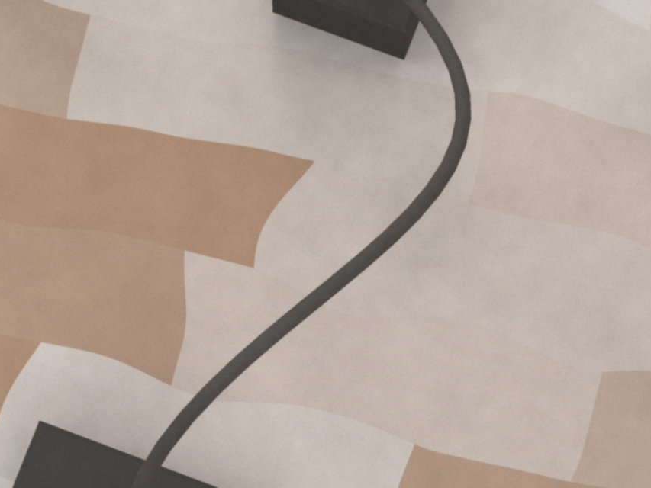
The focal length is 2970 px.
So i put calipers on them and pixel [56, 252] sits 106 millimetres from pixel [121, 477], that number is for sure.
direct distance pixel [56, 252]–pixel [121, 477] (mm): 106
